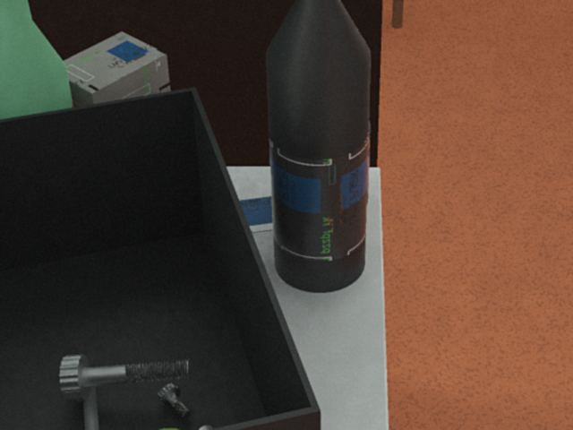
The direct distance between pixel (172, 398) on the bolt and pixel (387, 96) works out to 1.779 meters.
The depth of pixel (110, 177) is 1.04 meters.
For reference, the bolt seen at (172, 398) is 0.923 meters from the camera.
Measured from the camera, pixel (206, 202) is 1.052 meters away.
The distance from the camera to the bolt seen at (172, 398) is 0.923 meters.
